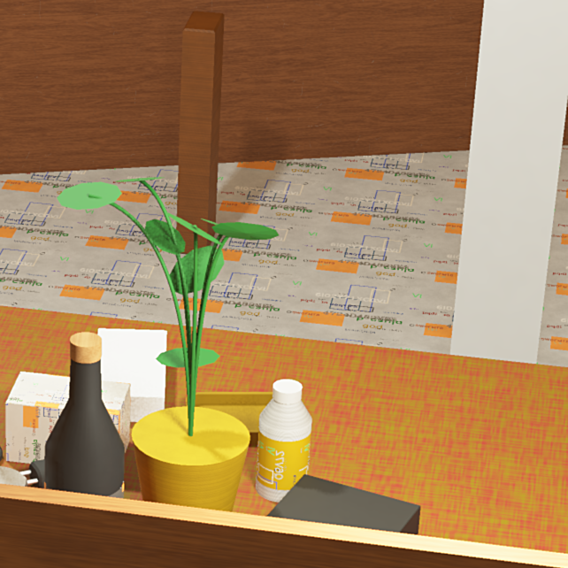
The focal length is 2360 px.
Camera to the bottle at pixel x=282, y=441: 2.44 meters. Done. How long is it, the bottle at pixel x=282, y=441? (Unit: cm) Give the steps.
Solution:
Depth ~ 244.0 cm (your figure)
Edge pixels: (280, 499), (288, 379)
Apparent size = sqrt((288 - 280)**2 + (499 - 379)**2) = 120 px
Physical size = depth * apparent size / focal length = 244.0 * 120 / 2360 = 12.4 cm
